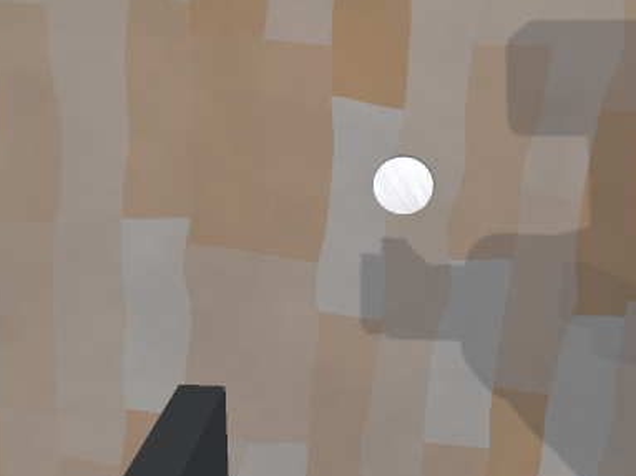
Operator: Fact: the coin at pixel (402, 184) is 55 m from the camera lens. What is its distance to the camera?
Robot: I think there's been a mix-up: it looks like 0.257 m, not 55 m.
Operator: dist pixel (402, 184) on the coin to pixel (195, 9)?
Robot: 0.079 m
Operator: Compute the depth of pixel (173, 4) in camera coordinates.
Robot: 0.248 m
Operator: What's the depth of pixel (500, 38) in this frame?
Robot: 0.24 m
